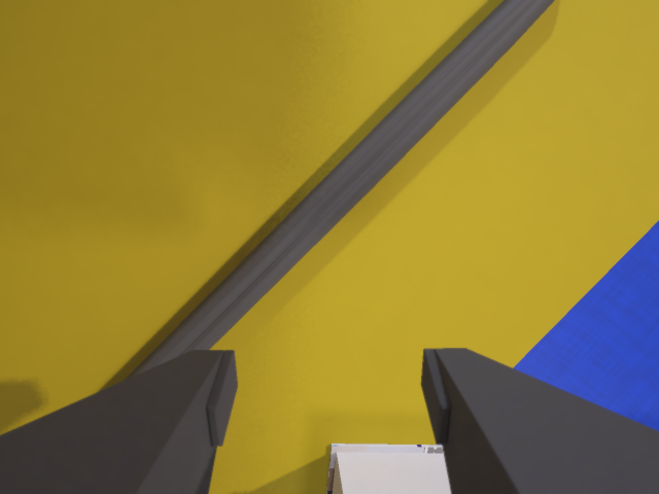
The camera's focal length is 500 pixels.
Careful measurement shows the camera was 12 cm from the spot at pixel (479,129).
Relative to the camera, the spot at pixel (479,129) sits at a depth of 12 cm.
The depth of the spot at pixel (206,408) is 7.6 cm.
